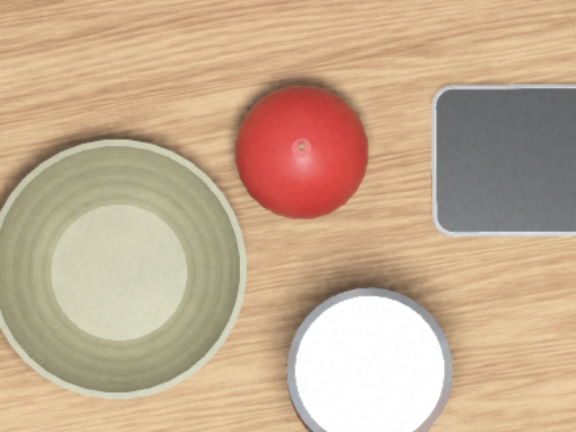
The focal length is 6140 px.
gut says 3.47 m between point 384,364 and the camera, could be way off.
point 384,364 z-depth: 2.73 m
